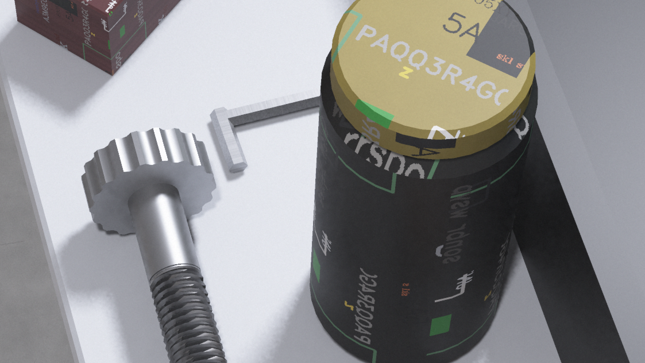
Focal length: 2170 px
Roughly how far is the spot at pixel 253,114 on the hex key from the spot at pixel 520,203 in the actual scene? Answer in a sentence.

Measured point to point, the spot at pixel 253,114 on the hex key and the spot at pixel 520,203 are 113 millimetres apart.

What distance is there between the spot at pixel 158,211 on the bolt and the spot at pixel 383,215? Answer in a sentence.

Going straight from the spot at pixel 158,211 on the bolt to the spot at pixel 383,215 covers 115 millimetres.

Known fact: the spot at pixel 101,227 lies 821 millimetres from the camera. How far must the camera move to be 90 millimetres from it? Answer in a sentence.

That comes to 731 millimetres.

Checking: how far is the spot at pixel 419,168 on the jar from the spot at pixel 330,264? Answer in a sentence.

From the spot at pixel 419,168 on the jar to the spot at pixel 330,264 it is 86 millimetres.

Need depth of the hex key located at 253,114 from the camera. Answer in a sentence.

The z-distance from the camera to the hex key located at 253,114 is 845 millimetres.

